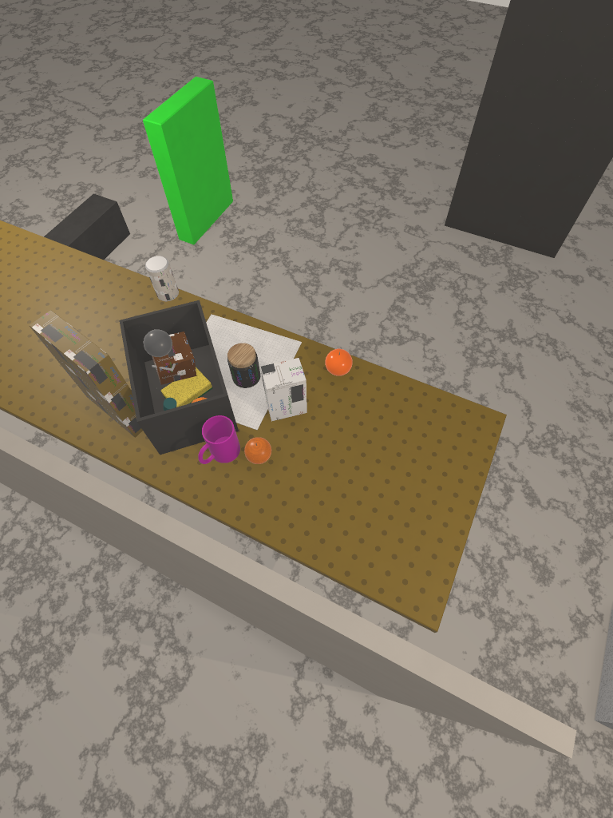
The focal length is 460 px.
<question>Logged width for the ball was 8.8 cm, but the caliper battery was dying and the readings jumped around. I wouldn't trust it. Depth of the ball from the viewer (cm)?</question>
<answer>107.8 cm</answer>
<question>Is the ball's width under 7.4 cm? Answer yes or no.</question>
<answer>yes</answer>
